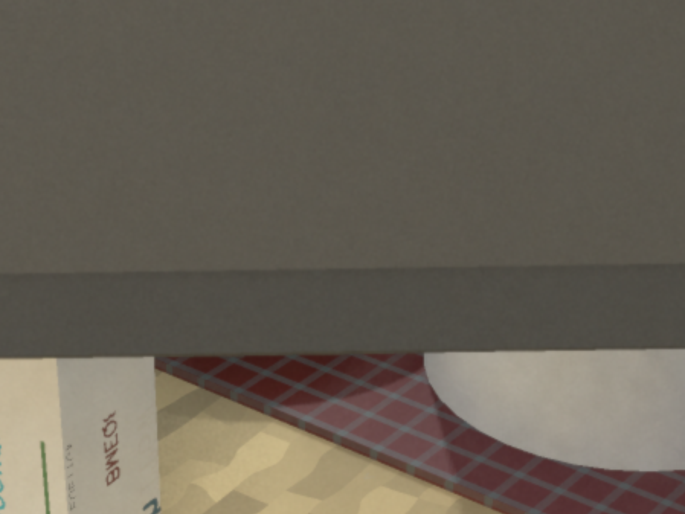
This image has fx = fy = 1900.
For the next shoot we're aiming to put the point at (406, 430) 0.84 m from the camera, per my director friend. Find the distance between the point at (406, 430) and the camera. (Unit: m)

0.42

